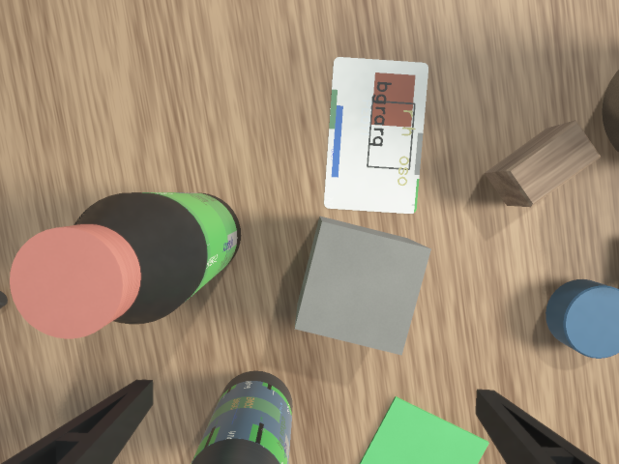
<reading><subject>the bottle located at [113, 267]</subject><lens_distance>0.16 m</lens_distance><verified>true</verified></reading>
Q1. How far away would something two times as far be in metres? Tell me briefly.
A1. That comes to 0.32 m.

